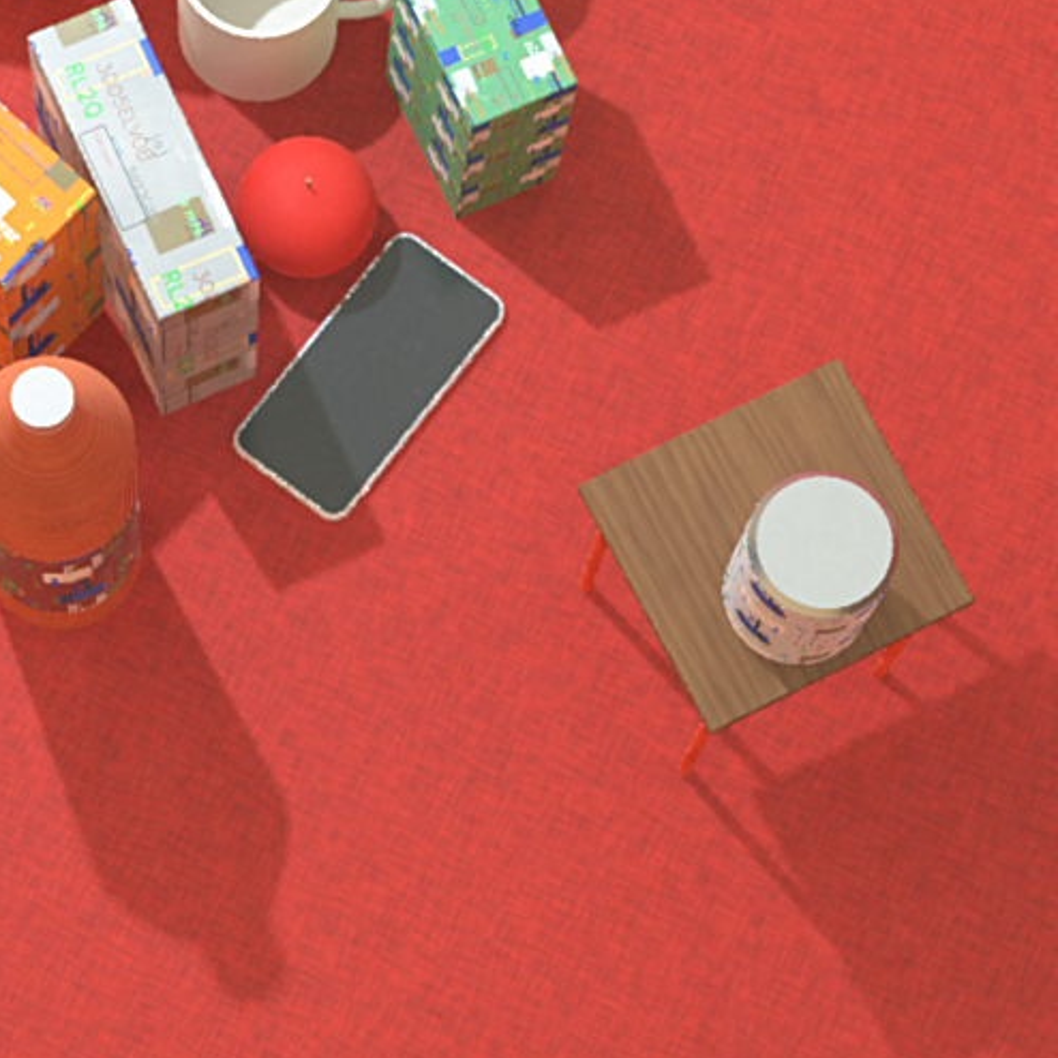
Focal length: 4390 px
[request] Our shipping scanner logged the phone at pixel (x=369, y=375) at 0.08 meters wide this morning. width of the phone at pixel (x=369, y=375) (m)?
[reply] 0.08 meters
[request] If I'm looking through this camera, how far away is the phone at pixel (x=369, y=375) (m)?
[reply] 2.58 meters
